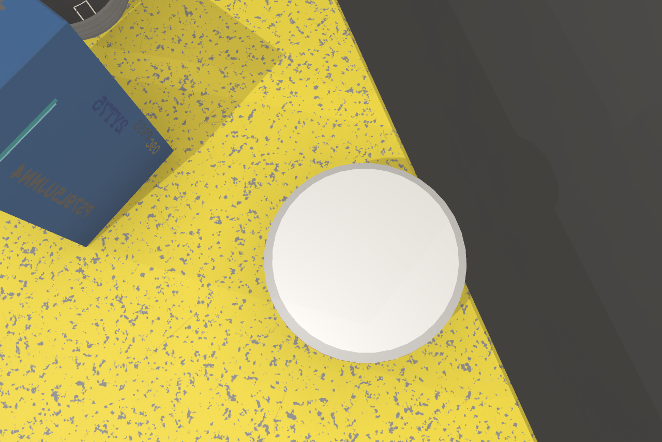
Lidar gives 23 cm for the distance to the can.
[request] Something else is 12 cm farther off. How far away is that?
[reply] 35 cm
